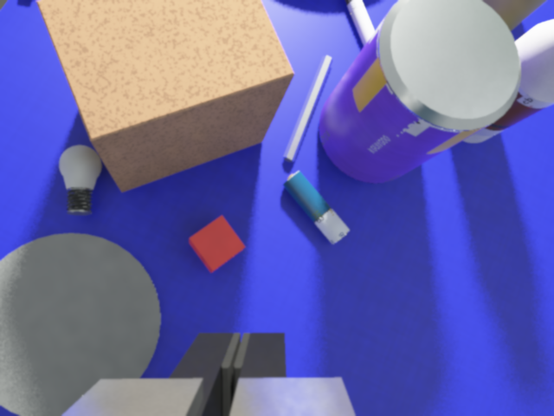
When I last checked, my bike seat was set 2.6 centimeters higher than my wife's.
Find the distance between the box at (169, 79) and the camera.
20.4 centimeters
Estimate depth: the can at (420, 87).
21.1 centimeters
